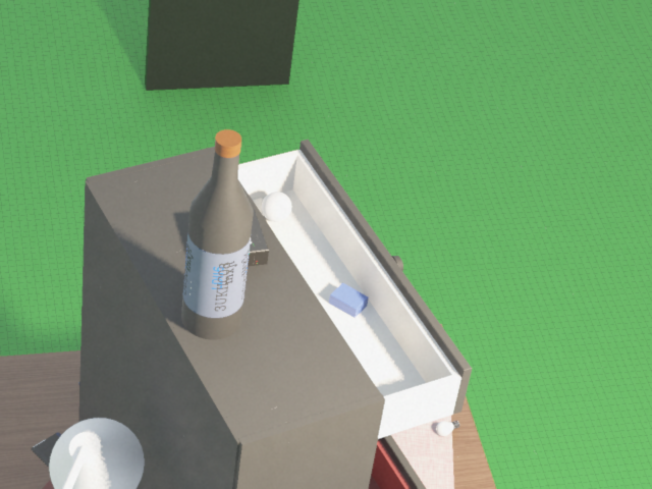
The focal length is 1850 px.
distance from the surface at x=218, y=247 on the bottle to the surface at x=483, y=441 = 1.9m
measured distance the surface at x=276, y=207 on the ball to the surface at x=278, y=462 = 0.5m
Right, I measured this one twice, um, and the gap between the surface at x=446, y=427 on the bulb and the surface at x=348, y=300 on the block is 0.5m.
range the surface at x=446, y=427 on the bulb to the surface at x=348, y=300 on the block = 0.5m
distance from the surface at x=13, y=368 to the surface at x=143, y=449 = 0.5m
